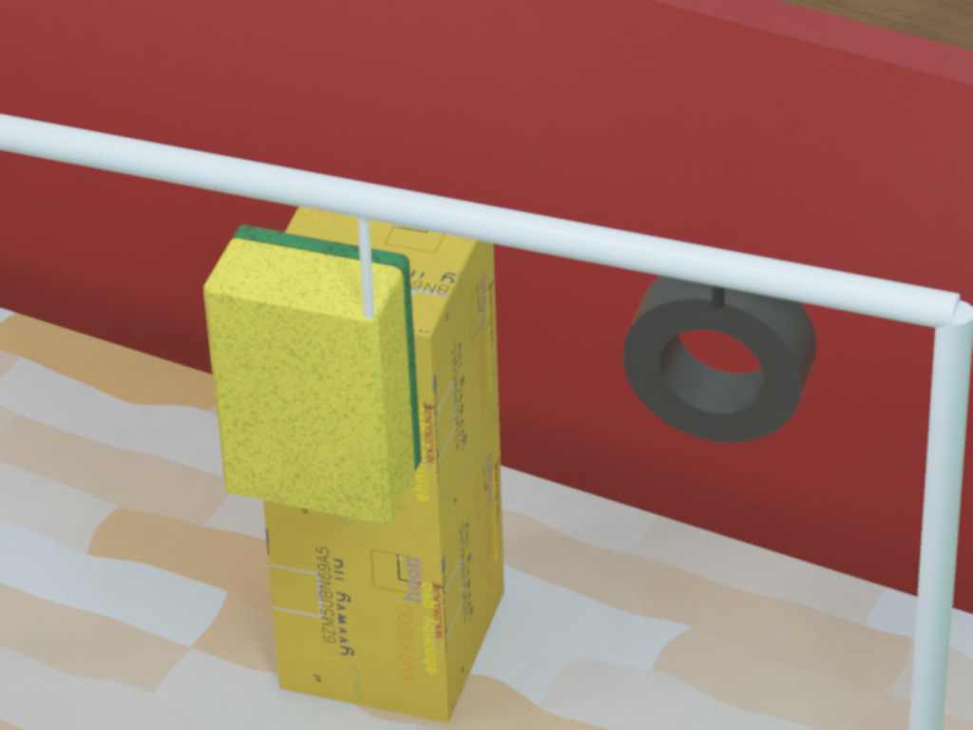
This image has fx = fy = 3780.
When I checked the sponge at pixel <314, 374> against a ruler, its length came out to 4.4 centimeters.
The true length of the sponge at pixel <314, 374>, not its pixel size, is 4.4 centimeters.
